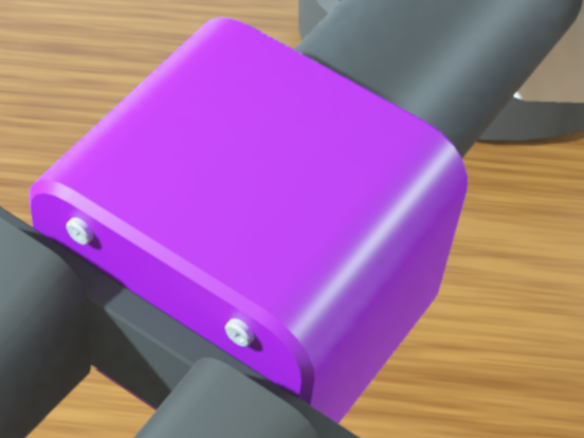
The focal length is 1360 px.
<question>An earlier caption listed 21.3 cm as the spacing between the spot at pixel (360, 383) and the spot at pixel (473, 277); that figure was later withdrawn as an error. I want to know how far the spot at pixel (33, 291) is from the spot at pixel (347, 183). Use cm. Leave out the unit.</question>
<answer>5.7</answer>
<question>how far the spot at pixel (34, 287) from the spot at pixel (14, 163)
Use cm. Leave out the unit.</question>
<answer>23.1</answer>
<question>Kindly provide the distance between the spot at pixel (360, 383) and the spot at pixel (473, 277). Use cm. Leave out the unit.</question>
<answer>16.8</answer>
